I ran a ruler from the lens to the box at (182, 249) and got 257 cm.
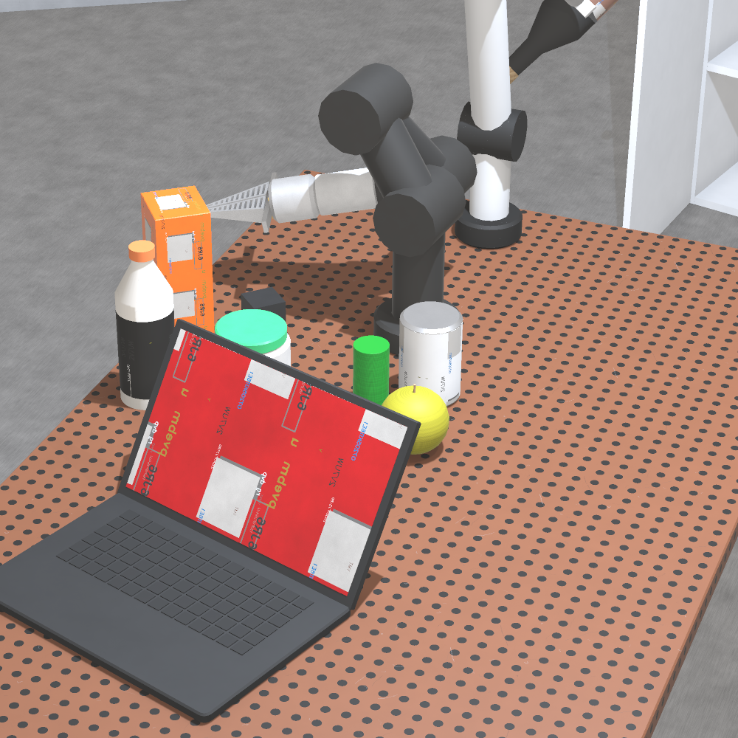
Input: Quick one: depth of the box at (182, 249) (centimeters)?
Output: 257
